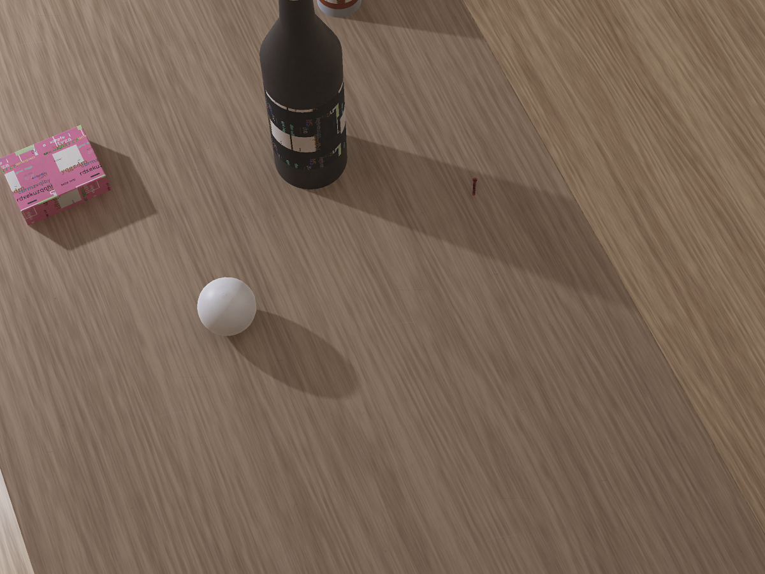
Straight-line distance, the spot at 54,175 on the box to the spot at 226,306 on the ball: 0.24 metres.
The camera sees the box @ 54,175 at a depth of 1.36 metres.
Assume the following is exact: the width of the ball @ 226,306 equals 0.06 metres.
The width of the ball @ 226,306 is 0.06 metres.
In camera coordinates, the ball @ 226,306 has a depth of 1.37 metres.
